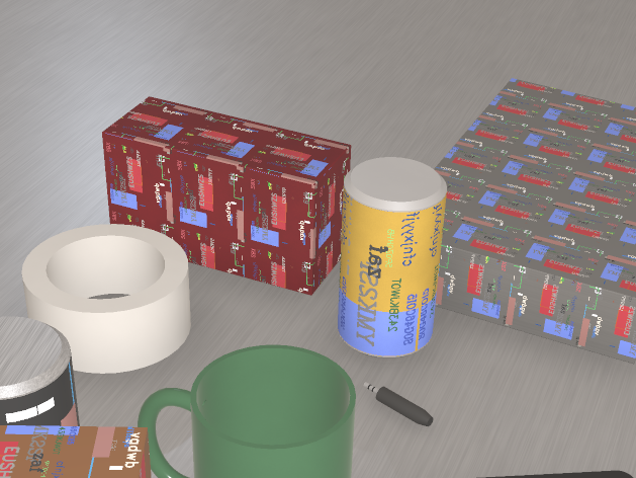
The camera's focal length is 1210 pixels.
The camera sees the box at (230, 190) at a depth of 84.7 cm.
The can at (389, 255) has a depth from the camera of 76.9 cm.
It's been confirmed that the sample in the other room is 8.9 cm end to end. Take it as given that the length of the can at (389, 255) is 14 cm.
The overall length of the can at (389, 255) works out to 14 cm.
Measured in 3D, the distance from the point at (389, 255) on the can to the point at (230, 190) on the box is 15.5 cm.
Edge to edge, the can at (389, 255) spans 6.6 cm.
